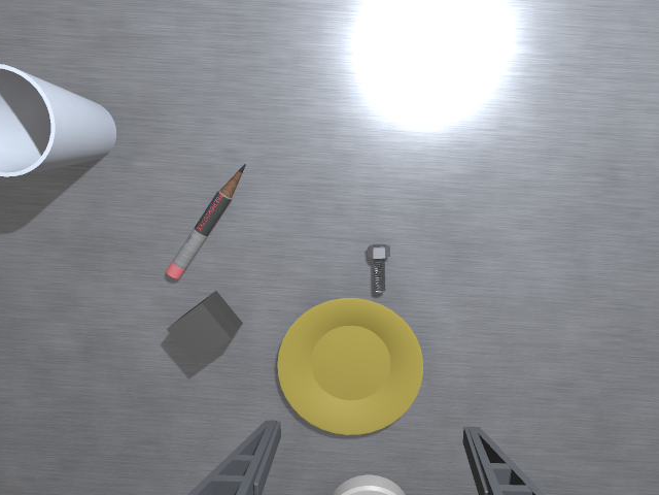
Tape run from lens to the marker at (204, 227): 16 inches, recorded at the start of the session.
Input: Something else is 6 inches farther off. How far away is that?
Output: 22 inches
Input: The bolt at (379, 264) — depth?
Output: 15.8 inches
